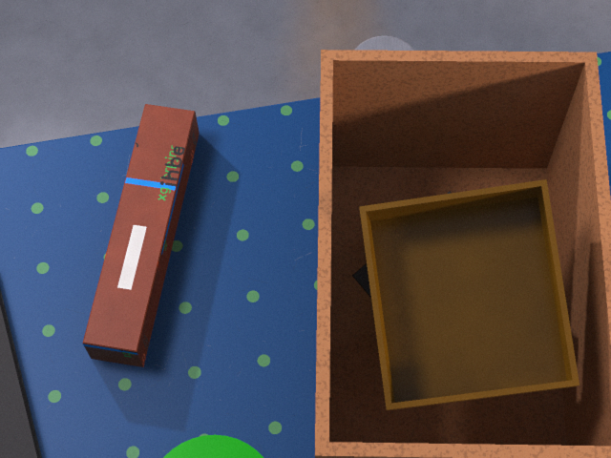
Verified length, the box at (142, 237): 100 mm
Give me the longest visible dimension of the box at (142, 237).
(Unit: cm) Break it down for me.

Actual size = 10.0 cm (as stated)
There's nothing to calculate: the length is 10.0 cm.
